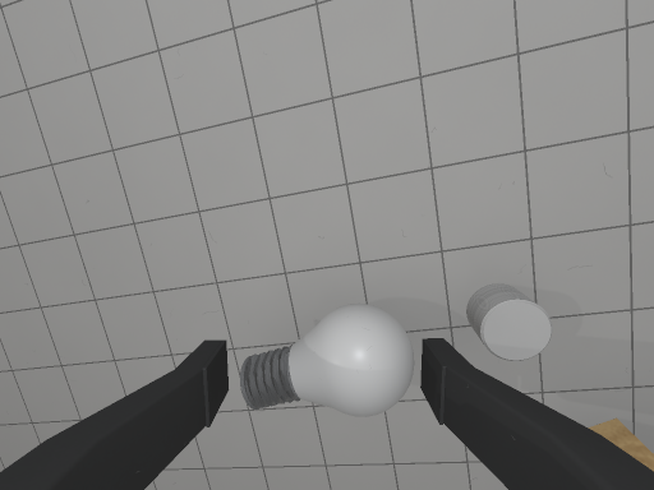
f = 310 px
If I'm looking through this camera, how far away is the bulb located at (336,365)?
~12.3 centimeters

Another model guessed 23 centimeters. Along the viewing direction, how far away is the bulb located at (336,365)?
~12.3 centimeters

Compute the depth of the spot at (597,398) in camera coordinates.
~15.7 centimeters

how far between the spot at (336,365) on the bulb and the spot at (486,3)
~16.3 centimeters

